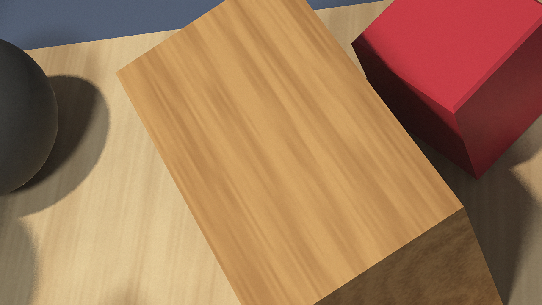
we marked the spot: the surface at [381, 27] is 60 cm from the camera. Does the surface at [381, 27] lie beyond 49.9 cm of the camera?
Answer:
yes
